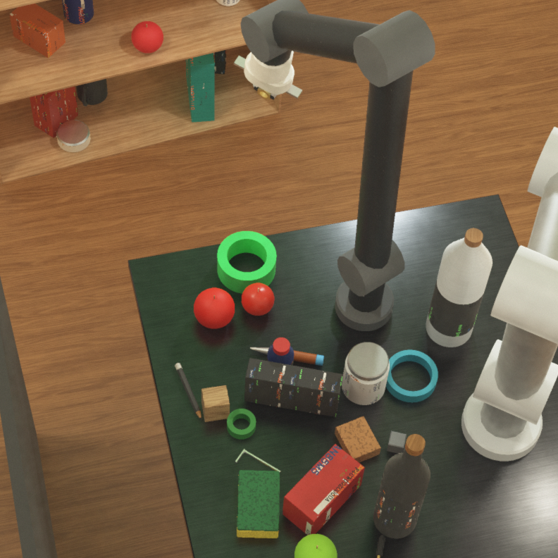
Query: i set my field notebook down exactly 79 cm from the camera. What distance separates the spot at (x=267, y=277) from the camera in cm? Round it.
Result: about 272 cm
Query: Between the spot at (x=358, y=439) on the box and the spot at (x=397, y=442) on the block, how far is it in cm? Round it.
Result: about 7 cm
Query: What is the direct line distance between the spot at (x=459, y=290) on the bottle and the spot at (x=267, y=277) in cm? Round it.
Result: about 39 cm
